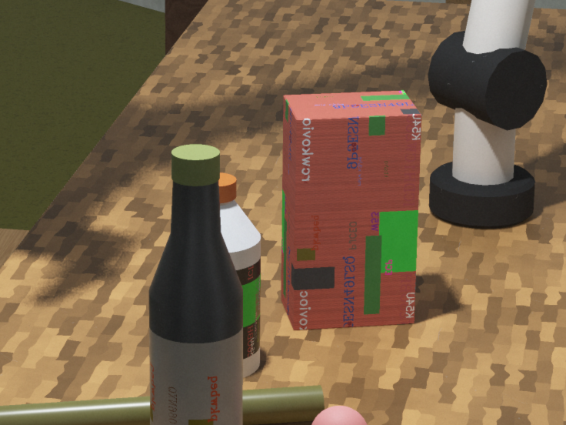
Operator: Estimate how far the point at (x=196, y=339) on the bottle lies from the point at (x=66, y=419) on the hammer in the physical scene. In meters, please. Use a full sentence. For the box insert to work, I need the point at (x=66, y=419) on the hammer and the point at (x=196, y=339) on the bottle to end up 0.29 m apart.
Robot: Going straight from the point at (x=66, y=419) on the hammer to the point at (x=196, y=339) on the bottle covers 0.16 m.
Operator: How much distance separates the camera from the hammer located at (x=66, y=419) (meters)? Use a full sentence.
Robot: The distance from the camera to the hammer located at (x=66, y=419) is 1.4 m.
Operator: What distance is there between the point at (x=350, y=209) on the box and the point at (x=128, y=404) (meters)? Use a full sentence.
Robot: Going straight from the point at (x=350, y=209) on the box to the point at (x=128, y=404) covers 0.26 m.
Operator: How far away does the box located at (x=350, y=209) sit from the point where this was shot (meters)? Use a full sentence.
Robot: The depth at the box located at (x=350, y=209) is 1.56 m.
